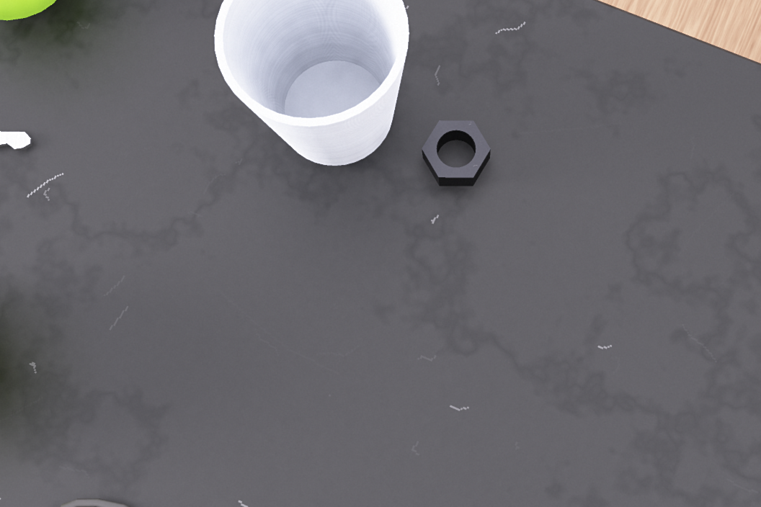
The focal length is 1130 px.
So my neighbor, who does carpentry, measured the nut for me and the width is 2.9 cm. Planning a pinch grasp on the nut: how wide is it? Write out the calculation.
Physical size ≈ 2.9 cm (as stated)
So the width is 2.9 cm.
